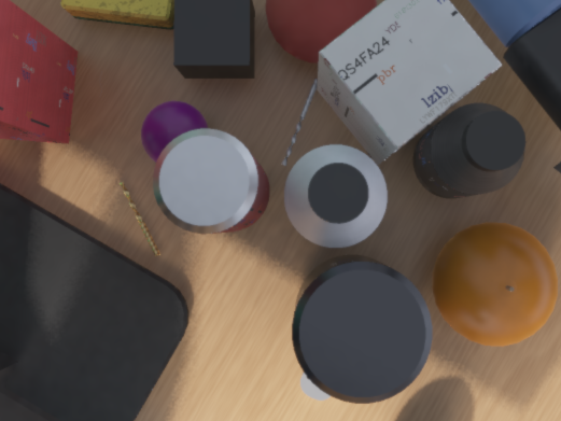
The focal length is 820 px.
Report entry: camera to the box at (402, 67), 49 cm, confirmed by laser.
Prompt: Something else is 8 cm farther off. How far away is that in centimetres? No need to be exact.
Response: 57

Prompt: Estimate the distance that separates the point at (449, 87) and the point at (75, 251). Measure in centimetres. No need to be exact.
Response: 31

